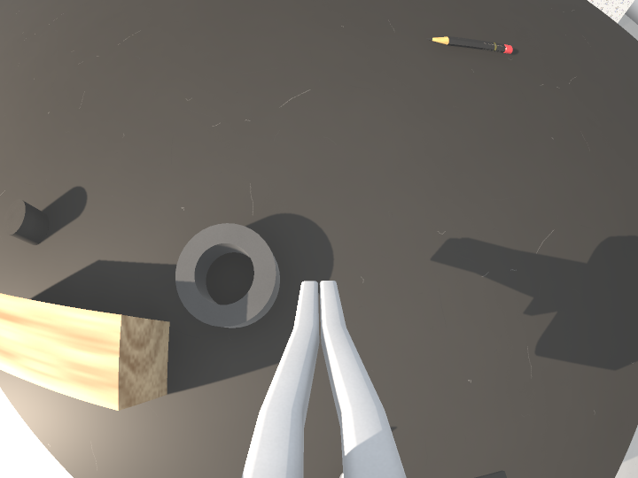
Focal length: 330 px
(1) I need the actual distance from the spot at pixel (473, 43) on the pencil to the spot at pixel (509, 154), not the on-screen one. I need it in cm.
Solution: Roughly 11.3 centimeters
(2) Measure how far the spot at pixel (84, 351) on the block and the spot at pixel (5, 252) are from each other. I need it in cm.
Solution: Roughly 16.7 centimeters
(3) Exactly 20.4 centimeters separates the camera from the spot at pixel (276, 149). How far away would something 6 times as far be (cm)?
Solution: 122.4 centimeters
